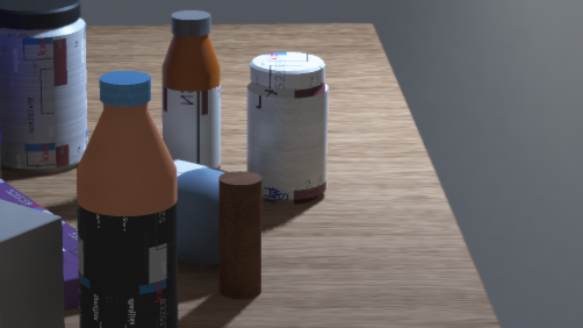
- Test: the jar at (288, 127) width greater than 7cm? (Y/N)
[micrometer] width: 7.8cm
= Y
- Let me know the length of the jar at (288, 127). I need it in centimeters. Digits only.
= 14.8
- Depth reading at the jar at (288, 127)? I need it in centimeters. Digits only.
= 191.1
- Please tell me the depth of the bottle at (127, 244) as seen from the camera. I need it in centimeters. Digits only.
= 150
